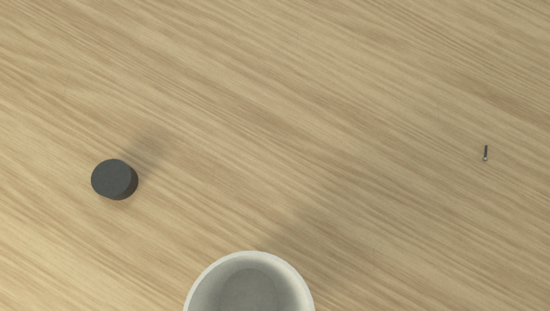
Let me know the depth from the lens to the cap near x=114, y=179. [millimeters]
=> 329
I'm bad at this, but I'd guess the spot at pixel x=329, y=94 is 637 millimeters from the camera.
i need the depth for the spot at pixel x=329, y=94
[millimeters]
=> 400
